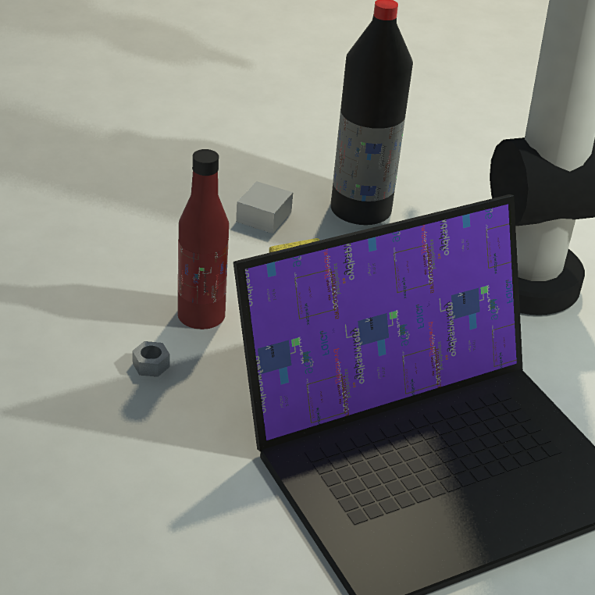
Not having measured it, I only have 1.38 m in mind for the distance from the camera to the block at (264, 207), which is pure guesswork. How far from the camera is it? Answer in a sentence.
The camera is separated from the block at (264, 207) by 1.63 m.
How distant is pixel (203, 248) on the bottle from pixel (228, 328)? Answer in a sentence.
The distance from pixel (203, 248) on the bottle to pixel (228, 328) is 0.13 m.
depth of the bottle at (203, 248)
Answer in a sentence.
Along the camera's viewing axis, the bottle at (203, 248) is 1.39 m out.
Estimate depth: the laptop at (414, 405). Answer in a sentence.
Measured from the camera, the laptop at (414, 405) is 1.37 m away.
